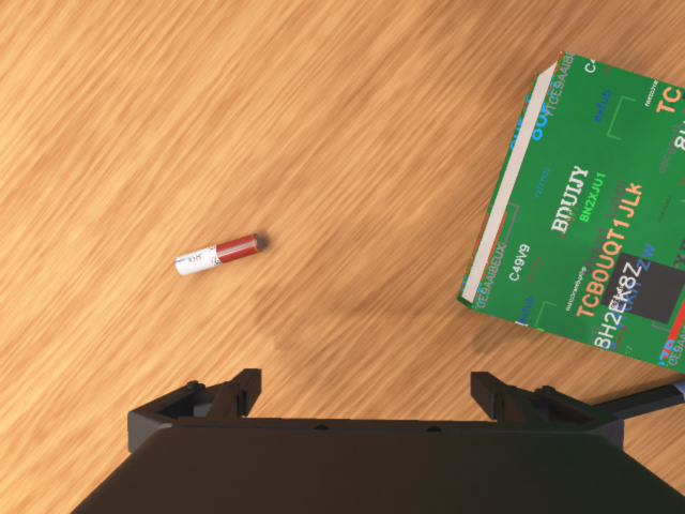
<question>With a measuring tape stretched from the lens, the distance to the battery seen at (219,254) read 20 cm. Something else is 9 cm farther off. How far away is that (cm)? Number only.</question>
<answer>29</answer>
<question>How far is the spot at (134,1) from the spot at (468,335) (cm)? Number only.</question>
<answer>30</answer>
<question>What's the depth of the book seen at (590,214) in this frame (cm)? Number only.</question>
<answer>18.1</answer>
